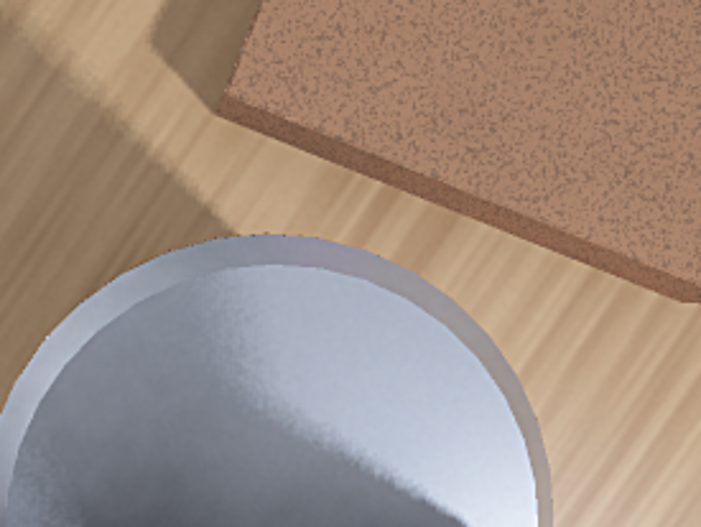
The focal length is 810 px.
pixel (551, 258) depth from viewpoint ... 22.8 centimetres.
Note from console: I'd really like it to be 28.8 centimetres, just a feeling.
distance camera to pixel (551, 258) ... 22.8 centimetres.
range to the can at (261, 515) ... 9.7 centimetres.
